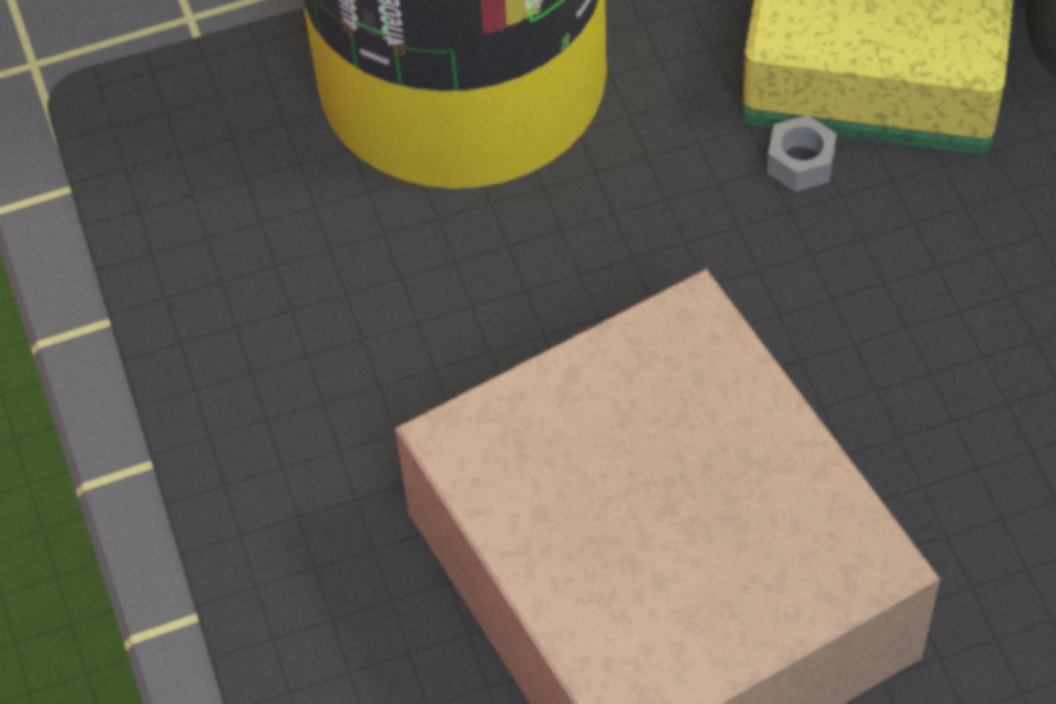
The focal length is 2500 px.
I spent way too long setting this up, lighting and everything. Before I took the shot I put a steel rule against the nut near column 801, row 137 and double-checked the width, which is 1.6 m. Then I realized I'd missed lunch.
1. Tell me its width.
1.6 m can't be right. It looks like about 1.6 cm.
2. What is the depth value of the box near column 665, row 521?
54.1 cm from the camera.
